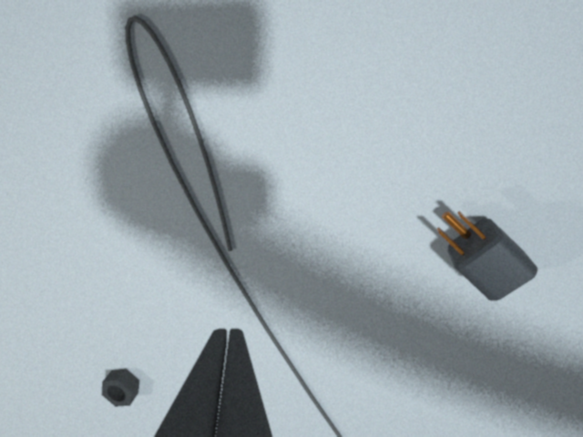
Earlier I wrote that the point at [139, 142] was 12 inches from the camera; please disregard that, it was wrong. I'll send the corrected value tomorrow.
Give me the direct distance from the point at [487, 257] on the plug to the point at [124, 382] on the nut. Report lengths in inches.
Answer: 10.7 inches
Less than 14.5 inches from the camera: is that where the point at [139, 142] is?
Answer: yes
